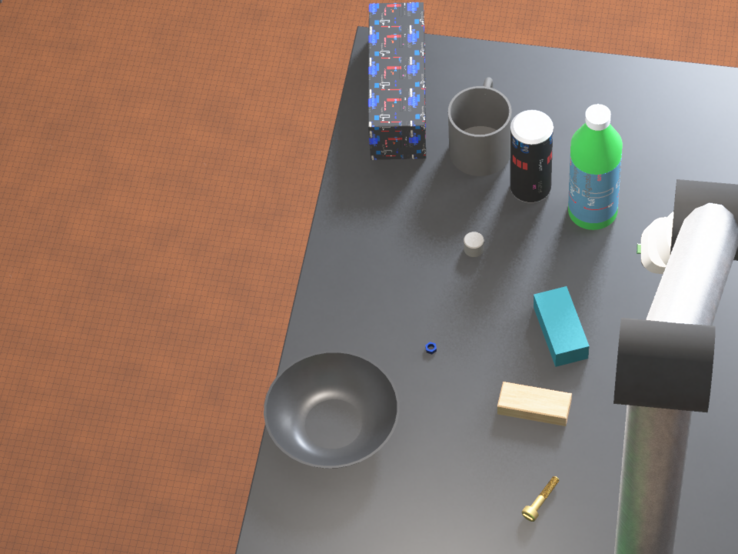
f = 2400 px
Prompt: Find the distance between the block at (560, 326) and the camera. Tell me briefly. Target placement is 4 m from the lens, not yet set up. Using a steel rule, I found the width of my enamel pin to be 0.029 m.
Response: Somewhere near 2.95 m.

